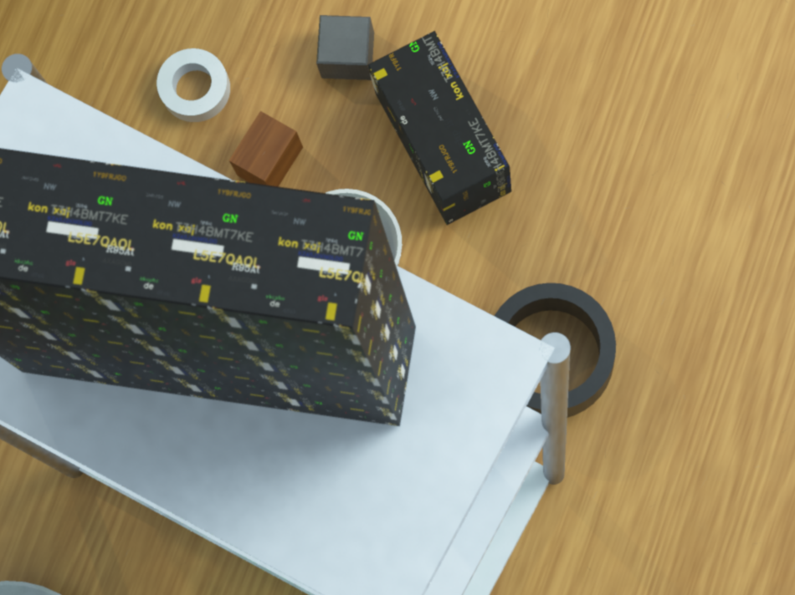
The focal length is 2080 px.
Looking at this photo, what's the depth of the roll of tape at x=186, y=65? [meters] 1.69
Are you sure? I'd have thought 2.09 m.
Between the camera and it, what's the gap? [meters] 1.69
